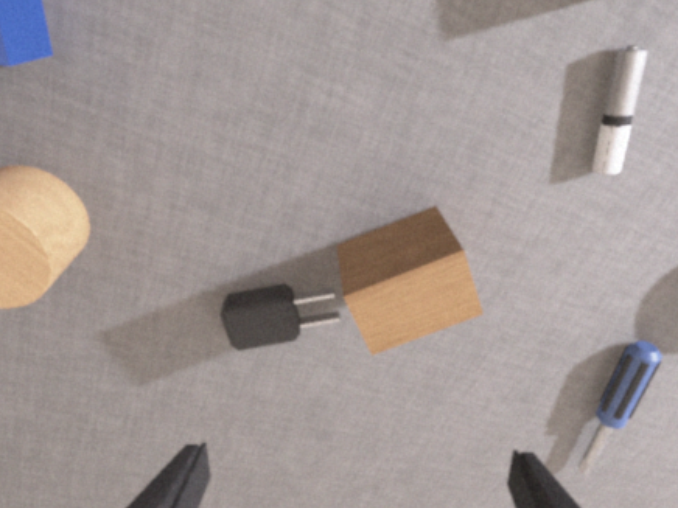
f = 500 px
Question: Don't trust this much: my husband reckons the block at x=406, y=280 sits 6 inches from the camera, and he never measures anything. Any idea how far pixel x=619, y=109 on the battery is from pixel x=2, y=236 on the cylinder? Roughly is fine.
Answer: around 9 inches

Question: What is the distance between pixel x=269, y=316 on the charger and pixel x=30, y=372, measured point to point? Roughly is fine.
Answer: around 5 inches

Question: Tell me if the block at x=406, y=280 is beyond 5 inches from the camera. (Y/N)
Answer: Y

